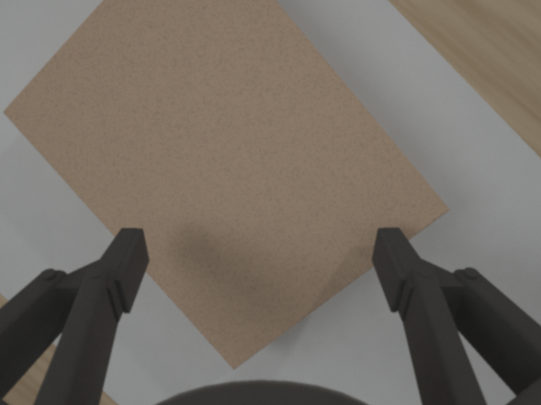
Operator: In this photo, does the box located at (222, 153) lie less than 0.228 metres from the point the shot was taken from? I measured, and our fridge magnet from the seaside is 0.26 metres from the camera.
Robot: Yes
